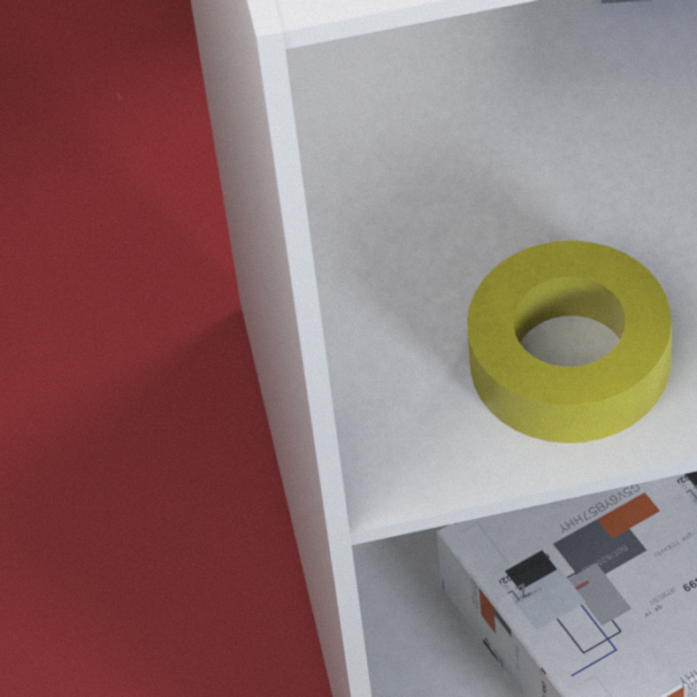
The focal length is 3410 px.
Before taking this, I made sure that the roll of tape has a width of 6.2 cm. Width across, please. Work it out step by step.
Real size ≈ 6.2 cm (from the question)
No estimate is needed, so the answer is 6.2 cm.
